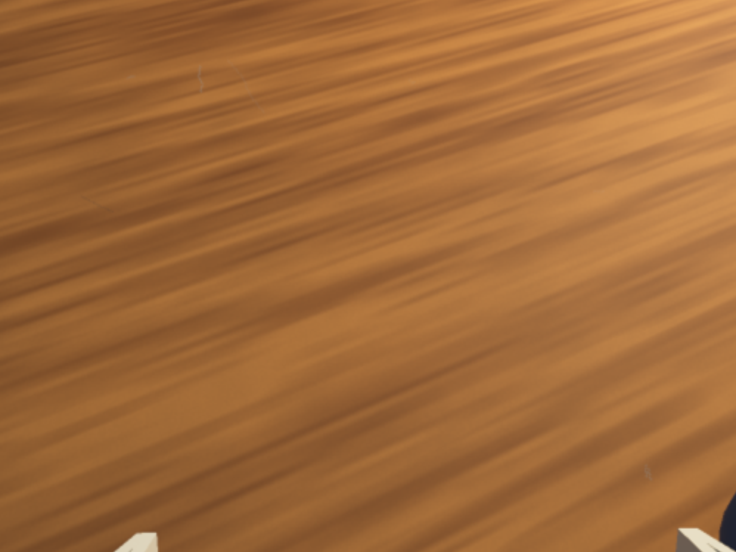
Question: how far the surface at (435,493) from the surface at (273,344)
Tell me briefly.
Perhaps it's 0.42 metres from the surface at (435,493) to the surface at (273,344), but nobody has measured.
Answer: ~0.06 metres

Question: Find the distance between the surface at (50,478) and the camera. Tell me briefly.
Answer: About 0.16 metres.

